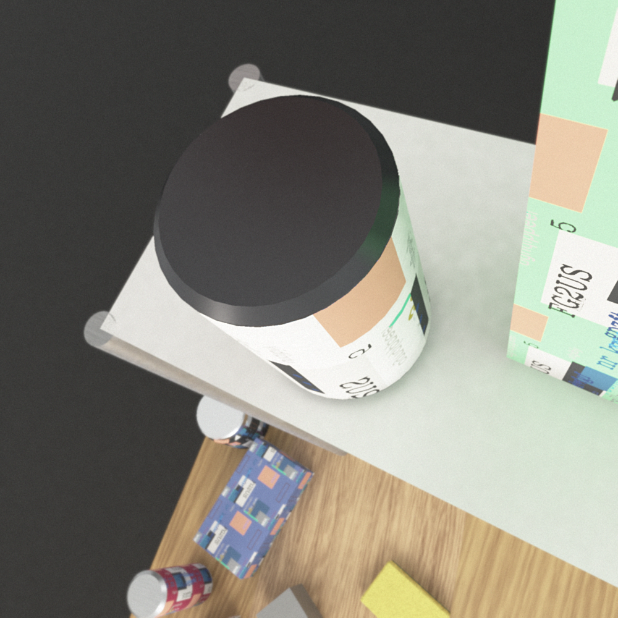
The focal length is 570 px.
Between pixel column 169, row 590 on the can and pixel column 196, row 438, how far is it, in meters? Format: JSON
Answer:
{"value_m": 0.917}
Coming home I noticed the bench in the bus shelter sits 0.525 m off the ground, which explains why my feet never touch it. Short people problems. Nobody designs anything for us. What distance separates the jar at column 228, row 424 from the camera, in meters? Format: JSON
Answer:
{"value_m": 0.758}
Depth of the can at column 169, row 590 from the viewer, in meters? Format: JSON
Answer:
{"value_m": 0.677}
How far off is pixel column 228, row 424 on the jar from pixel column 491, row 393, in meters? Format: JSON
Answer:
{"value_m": 0.569}
